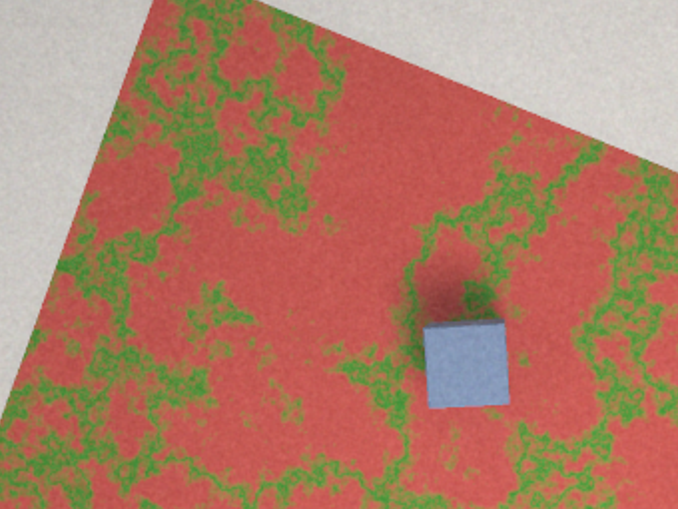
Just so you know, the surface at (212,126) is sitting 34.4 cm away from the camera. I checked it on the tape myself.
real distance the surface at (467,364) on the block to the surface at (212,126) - 13.9 cm.
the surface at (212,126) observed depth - 34.4 cm.
